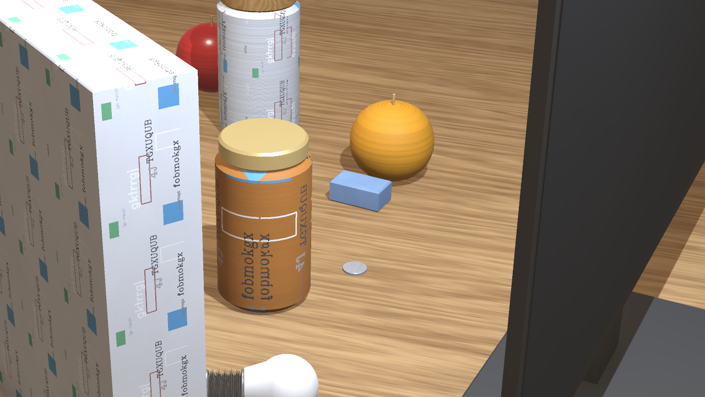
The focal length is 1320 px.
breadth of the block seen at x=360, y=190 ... 1 inch.
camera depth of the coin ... 42 inches.
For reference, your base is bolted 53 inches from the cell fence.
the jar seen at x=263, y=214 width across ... 3 inches.
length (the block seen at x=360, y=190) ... 2 inches.
